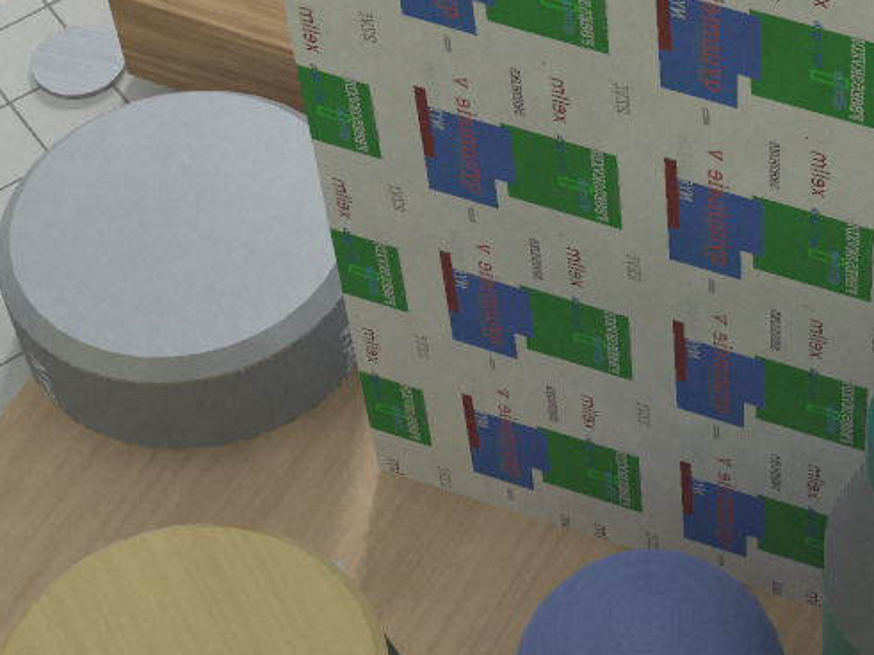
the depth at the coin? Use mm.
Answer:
723 mm.
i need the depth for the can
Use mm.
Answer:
641 mm.
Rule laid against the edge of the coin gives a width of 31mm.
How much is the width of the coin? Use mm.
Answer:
31 mm.
